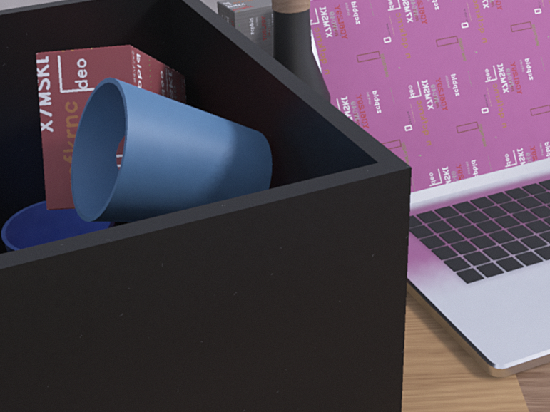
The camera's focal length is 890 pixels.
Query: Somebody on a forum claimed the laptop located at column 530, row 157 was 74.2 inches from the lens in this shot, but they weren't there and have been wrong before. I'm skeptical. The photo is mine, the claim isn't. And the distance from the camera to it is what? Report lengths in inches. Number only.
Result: 34.2
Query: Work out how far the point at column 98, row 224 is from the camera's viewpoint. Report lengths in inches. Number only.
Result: 27.9
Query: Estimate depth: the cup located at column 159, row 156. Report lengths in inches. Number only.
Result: 20
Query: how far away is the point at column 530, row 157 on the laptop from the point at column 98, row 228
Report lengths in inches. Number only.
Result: 16.7
